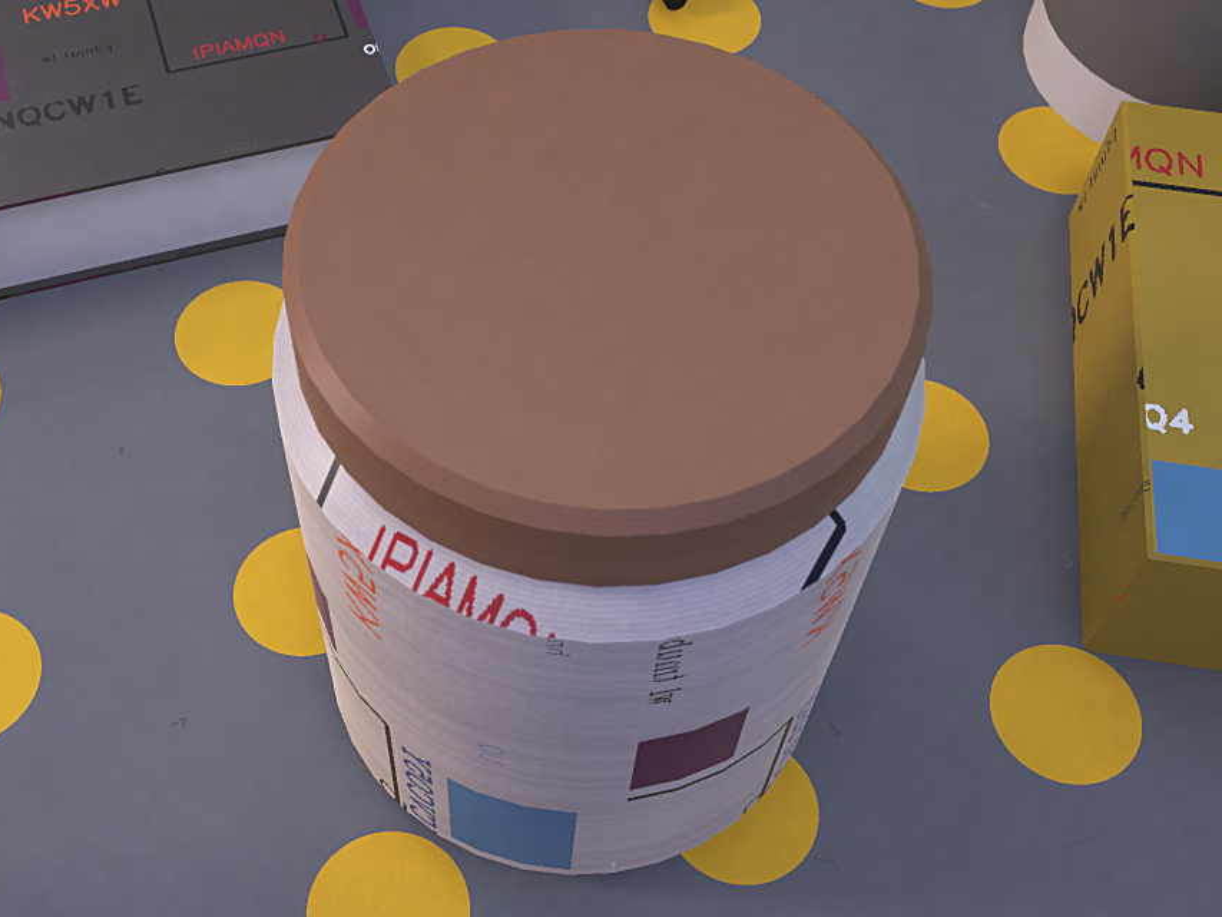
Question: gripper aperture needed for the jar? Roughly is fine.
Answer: Around 3 in.

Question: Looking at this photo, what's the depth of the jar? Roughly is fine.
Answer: Around 7 in.

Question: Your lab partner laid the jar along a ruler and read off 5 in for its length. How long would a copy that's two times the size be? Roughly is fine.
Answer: 10 in.

